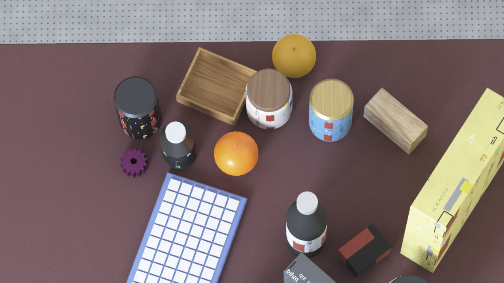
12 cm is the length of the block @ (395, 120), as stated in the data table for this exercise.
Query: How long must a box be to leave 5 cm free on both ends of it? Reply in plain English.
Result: That would be 22 cm.
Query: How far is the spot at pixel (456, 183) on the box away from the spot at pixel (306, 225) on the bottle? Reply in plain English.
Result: Straight line: 29 cm.
